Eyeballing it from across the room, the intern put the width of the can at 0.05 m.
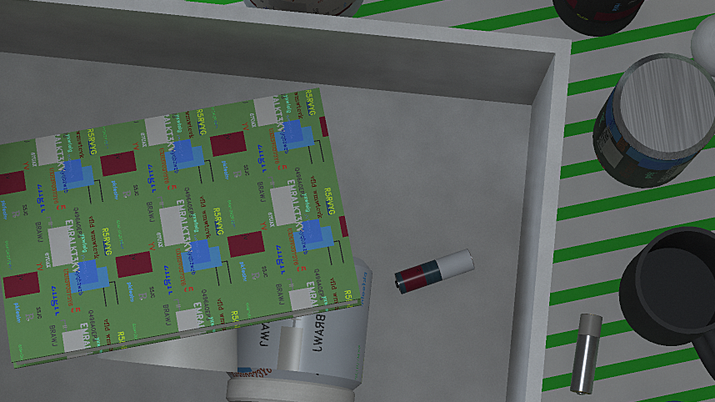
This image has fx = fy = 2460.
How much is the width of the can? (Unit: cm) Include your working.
Distance from the camera: about 149.0 cm
Edges: (613, 89), (698, 152)
Size in the image = sqrt((698 - 613)^2 + (152 - 89)^2) = 106 px
Actual size = distance from the camera * size in the image / focal length = 149.0 * 106 / 2460 = 6.4 cm
